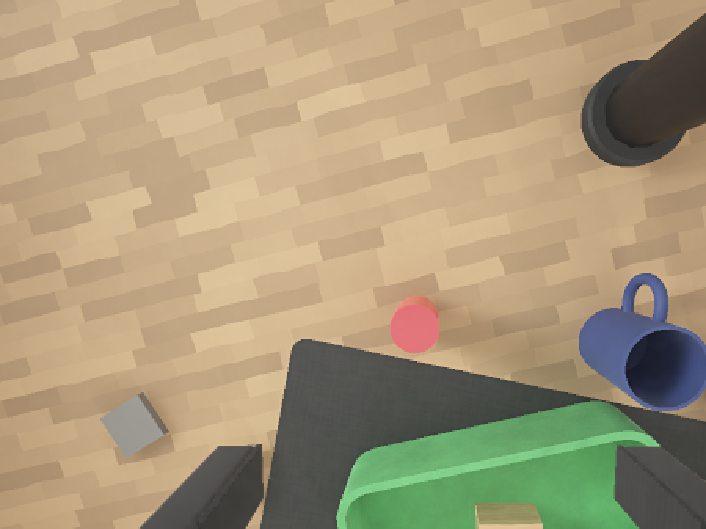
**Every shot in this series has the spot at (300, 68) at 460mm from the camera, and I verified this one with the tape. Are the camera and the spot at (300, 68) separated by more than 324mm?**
yep

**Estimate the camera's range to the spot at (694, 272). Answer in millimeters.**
about 404mm

